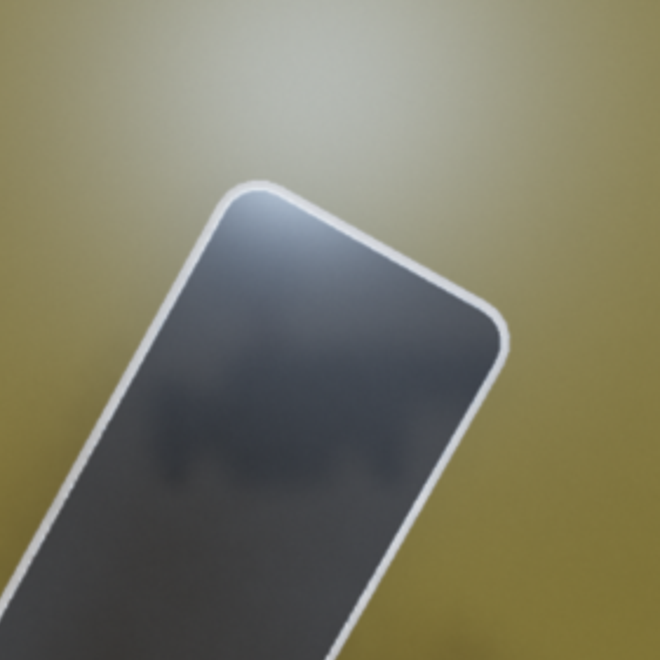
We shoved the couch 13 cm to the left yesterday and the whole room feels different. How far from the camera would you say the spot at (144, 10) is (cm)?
24.3 cm
